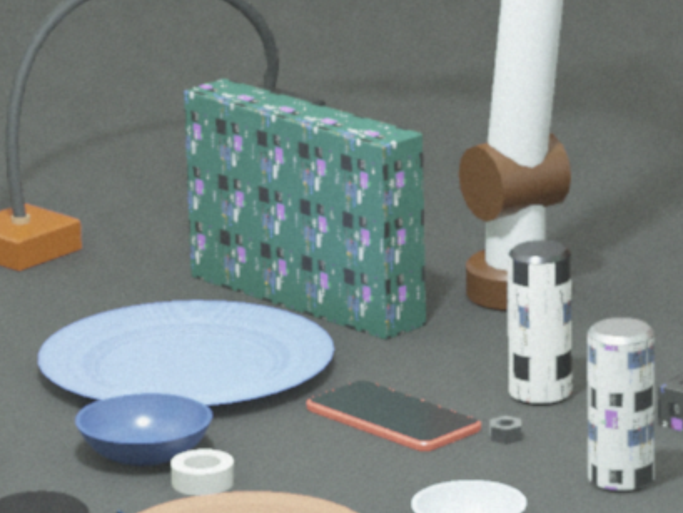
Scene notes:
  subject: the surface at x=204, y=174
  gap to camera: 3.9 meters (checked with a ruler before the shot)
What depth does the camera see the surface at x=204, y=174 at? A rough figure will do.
You said it's 3.9 meters.

